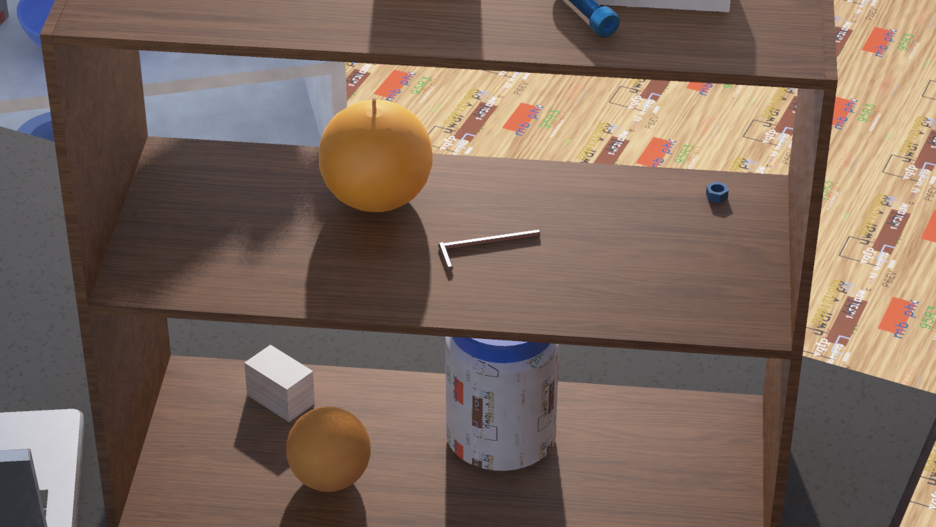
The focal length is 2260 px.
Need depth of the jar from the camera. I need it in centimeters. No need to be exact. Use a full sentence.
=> The z-distance from the camera to the jar is 149 cm.
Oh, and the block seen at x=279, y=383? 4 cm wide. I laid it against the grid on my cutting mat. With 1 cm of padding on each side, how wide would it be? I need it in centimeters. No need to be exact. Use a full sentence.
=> That comes to 6 cm.
